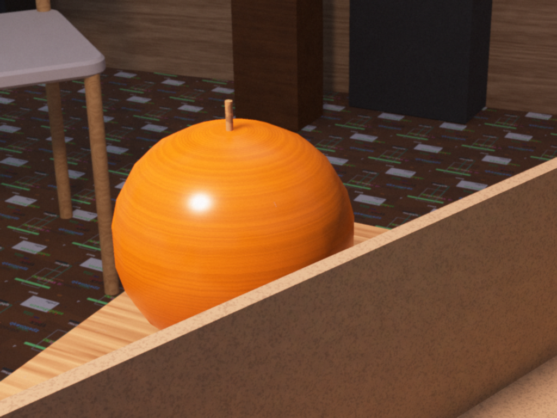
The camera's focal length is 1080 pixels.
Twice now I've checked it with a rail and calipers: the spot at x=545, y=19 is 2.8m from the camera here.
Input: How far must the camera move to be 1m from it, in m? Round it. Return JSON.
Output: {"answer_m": 1.8}
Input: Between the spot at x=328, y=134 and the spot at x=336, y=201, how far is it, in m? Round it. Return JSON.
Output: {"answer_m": 2.44}
